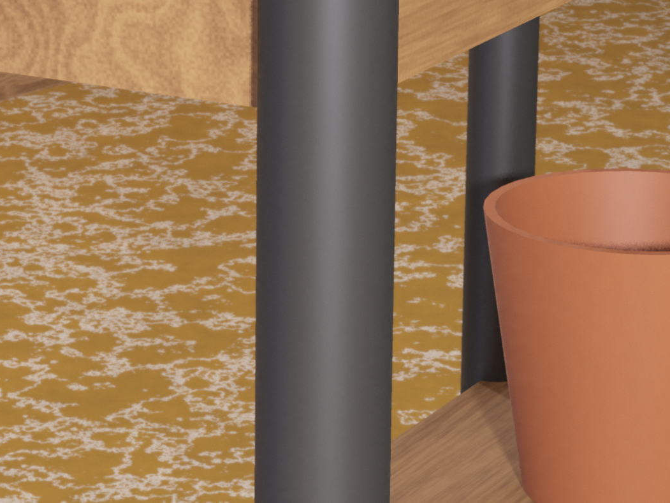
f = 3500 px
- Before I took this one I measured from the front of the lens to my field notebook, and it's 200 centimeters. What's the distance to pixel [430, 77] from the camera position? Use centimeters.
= 506.5
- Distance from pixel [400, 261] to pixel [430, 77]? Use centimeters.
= 92
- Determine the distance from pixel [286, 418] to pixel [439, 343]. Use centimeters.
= 339
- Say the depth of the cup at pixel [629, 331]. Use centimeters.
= 88.2
